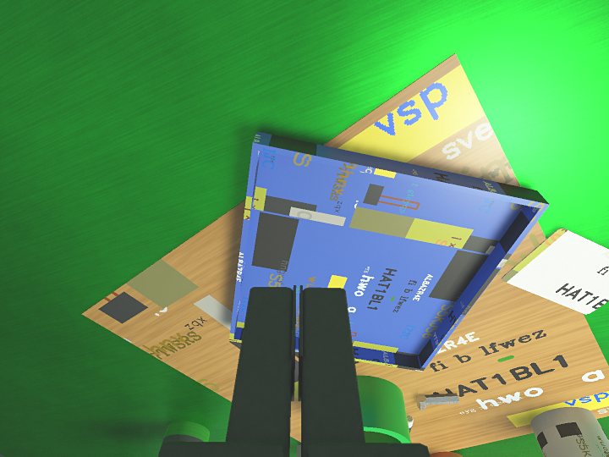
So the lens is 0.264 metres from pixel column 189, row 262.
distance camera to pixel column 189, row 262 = 0.264 metres
